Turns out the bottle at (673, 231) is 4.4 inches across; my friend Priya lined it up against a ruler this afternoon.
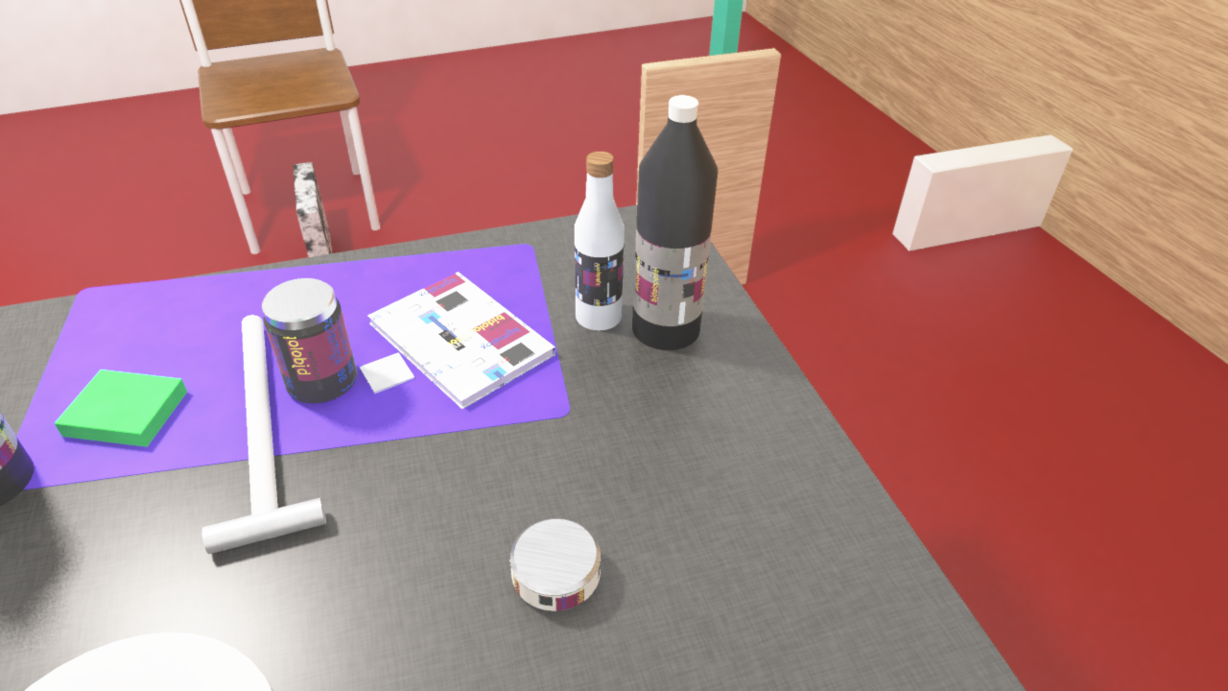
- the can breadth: 4.3 inches
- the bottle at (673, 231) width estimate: 4.4 inches
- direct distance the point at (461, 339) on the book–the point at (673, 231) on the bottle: 15.7 inches
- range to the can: 41 inches
